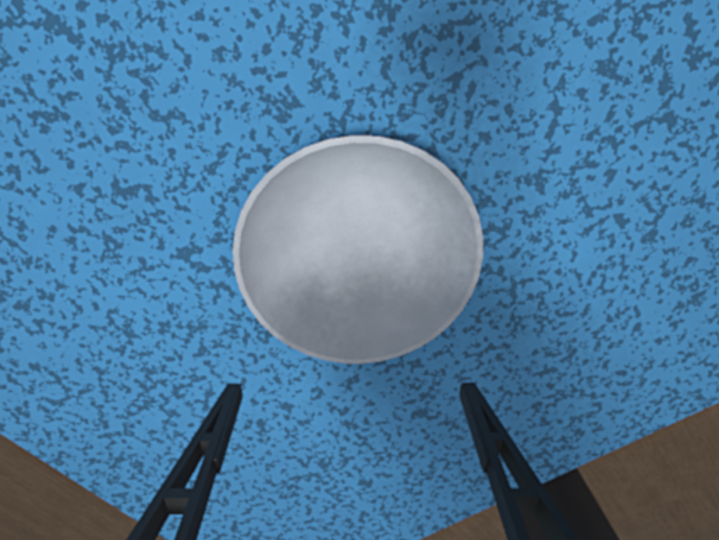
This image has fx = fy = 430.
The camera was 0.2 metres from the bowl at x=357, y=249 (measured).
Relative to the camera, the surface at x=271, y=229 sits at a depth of 0.184 metres.
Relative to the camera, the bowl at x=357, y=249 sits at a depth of 0.2 metres.
